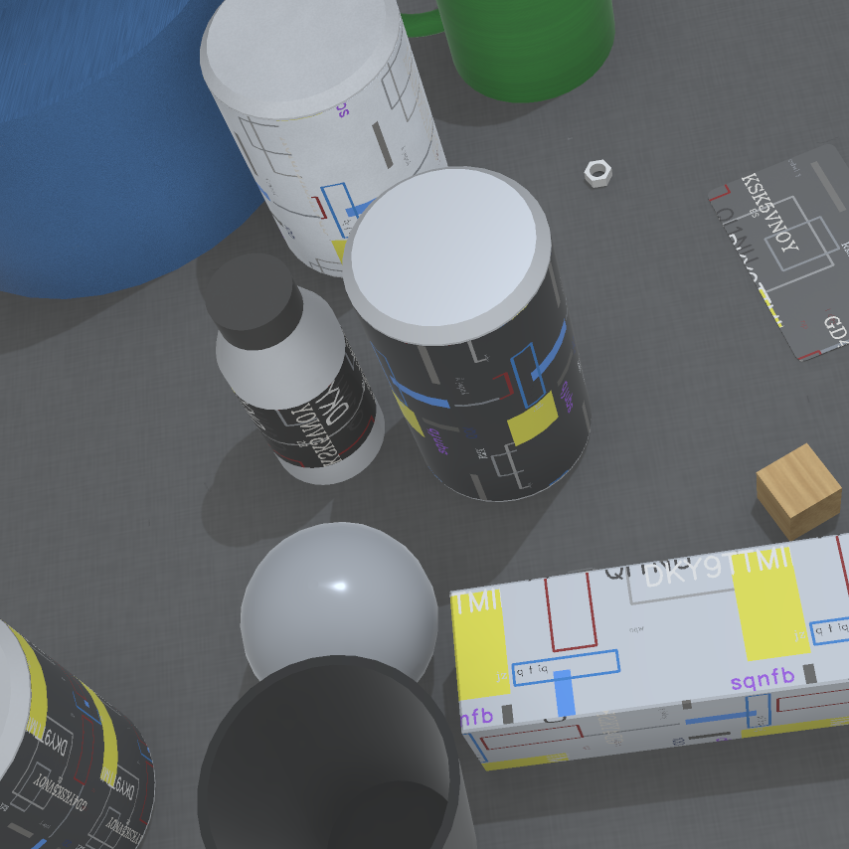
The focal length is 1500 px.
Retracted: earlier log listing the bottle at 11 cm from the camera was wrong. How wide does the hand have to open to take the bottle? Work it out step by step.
Distance ≈ 51.7 cm
Edges: (236, 396), (347, 340)
Span in the image = √((347 - 236)² + (396 - 340)²) = 124 px
True span = distance × span in the image / focal length = 51.7 × 124 / 1500 = 4.3 cm
